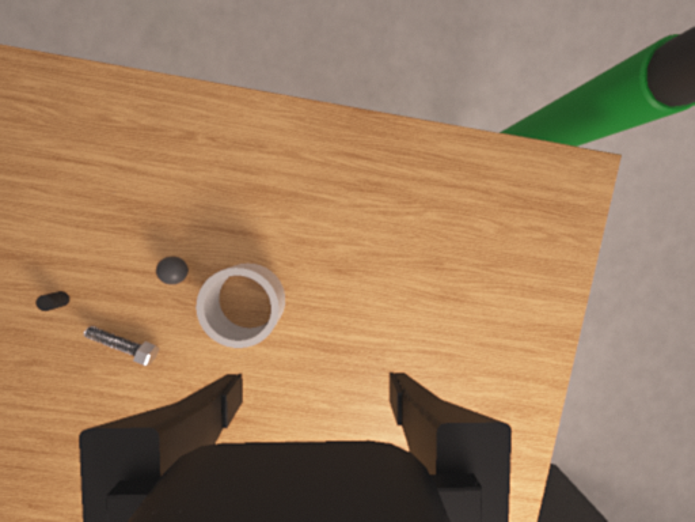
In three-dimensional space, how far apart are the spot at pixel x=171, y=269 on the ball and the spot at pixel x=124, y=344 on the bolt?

0.12 meters.

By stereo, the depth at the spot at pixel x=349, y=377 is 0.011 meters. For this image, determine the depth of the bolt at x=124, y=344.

0.4 meters.

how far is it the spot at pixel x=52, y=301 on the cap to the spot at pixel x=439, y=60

1.41 meters.

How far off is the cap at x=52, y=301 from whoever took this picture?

0.38 meters.

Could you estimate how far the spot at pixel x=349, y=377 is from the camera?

Roughly 0.43 meters. The 0.011 meters figure must have the wrong number or unit.

